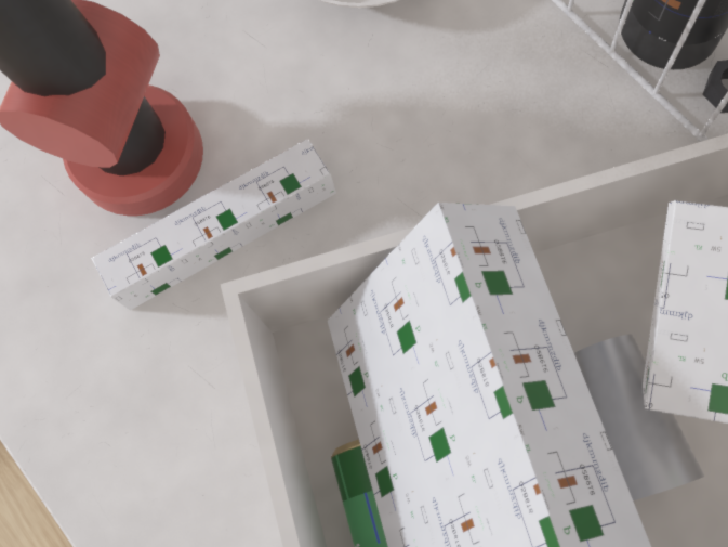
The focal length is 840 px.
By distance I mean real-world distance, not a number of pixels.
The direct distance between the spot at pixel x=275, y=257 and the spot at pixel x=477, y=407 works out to 26.8 centimeters.
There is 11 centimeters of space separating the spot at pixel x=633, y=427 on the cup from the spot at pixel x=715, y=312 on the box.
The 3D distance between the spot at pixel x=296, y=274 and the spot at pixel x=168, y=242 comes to 14.2 centimeters.
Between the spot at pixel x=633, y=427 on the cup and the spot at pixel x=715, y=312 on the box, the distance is 11 centimeters.
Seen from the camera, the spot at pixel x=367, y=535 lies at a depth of 54.6 centimeters.
